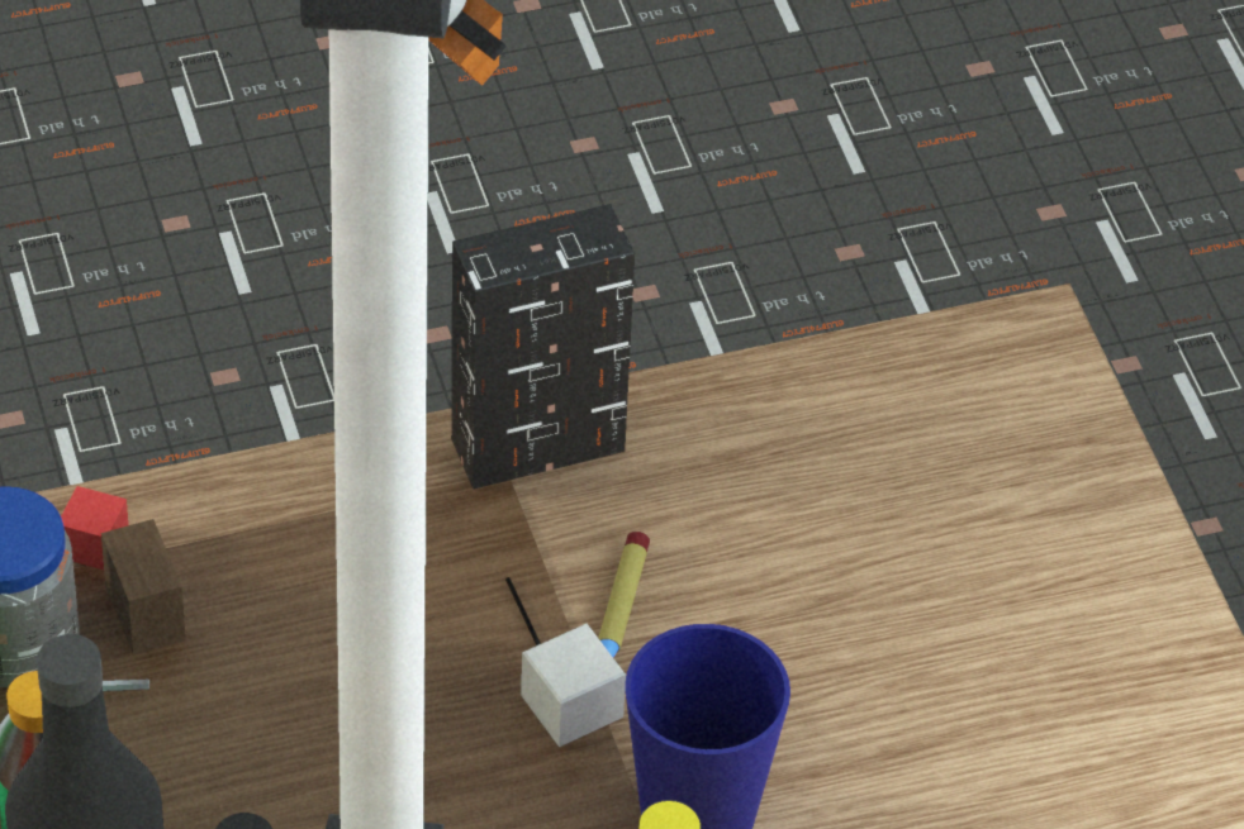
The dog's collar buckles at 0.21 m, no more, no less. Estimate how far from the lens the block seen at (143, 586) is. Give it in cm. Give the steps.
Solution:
Physical size ≈ 6.9 cm
Endpoints: (127, 527), (160, 647)
Size in pixels = √((160 - 127)² + (647 - 527)²) = 124 px
Focal length ≈ 4470 px
Depth = focal length × physical size / size in pixels = 4470 × 6.9 / 124 = 248.7 cm
